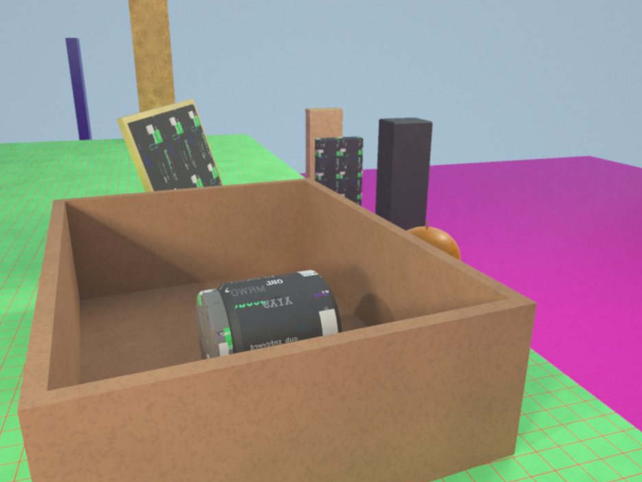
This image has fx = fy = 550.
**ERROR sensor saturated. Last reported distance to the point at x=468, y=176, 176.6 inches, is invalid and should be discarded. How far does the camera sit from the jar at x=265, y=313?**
16.5 inches

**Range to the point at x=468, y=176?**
197.5 inches

